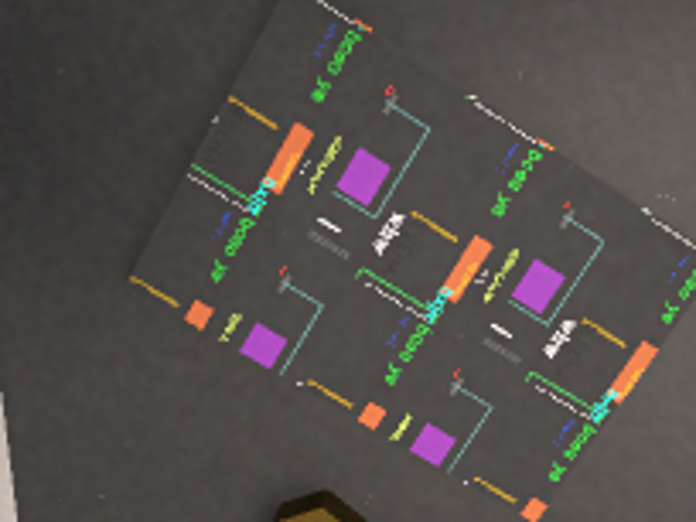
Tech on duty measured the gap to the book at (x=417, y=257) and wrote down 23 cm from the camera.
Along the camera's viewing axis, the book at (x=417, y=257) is 23 cm out.
